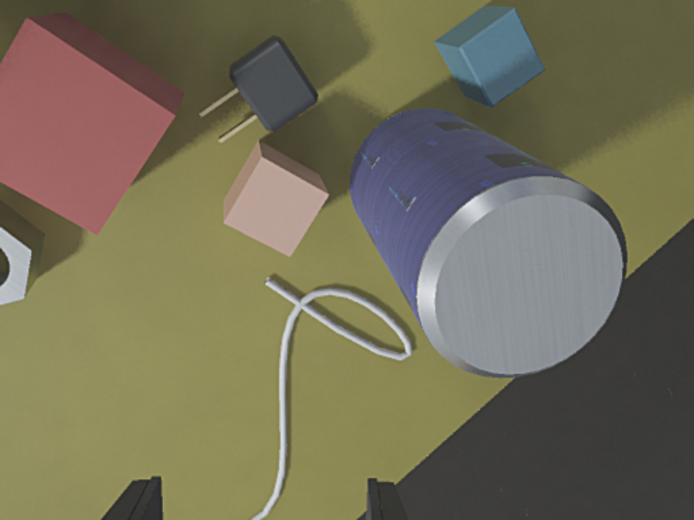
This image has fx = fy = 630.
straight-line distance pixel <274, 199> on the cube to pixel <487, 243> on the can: 106 mm.
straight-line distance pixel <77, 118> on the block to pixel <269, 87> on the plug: 71 mm.
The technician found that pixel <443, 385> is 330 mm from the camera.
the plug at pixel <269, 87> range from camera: 234 mm.
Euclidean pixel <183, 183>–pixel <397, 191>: 104 mm.
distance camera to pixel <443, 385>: 330 mm.
